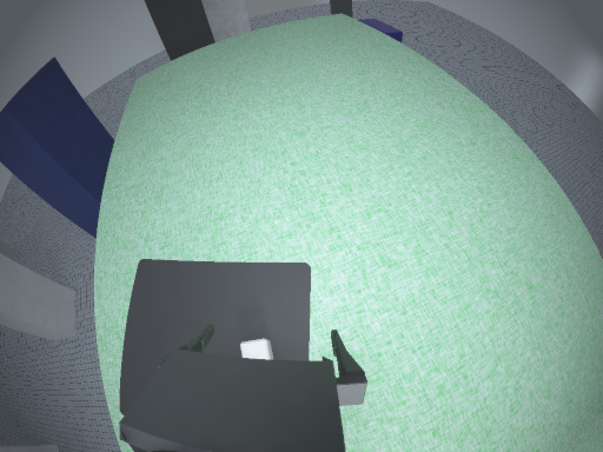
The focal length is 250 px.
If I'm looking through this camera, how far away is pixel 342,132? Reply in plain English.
Its depth is about 44.6 centimetres.
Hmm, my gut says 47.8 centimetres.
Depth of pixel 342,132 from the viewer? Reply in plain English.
About 44.6 centimetres.
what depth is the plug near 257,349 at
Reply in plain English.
That's 26.5 centimetres.
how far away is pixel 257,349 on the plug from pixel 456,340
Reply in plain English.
About 25 centimetres.
